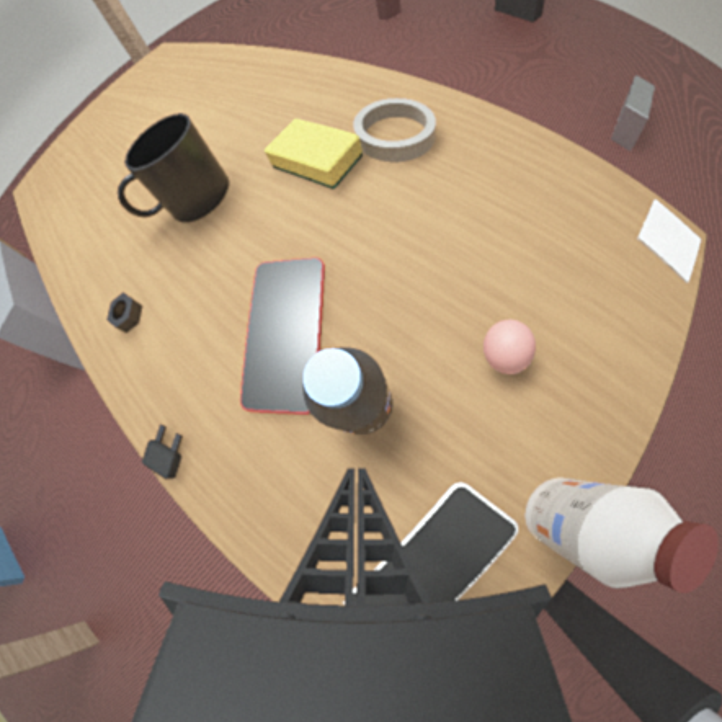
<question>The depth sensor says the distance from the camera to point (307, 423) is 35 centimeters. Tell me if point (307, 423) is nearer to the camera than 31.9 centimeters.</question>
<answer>no</answer>
